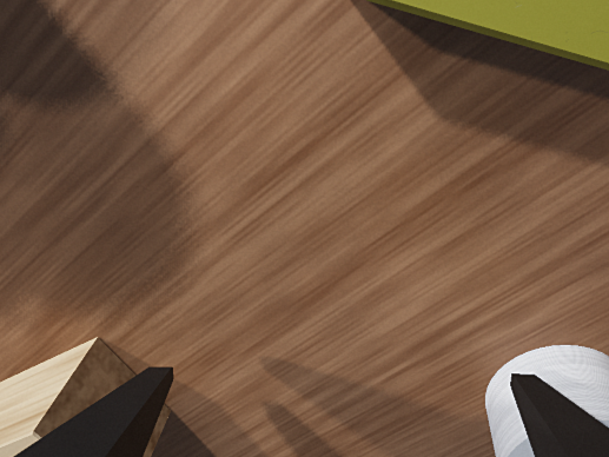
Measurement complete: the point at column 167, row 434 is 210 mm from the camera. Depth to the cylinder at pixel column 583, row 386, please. 150 mm
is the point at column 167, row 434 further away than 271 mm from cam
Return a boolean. false
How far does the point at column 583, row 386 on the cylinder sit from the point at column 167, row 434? 147 mm
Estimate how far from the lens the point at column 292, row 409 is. 195 mm
